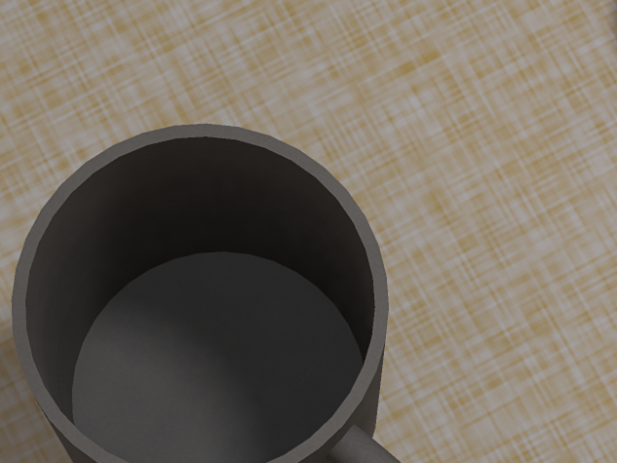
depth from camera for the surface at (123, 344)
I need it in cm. Roughly 62.9 cm
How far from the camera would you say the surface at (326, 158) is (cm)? Roughly 64.5 cm
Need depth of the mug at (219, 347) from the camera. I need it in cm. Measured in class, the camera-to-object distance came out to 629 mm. 62.9 cm
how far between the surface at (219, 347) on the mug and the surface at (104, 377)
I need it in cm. Roughly 3 cm
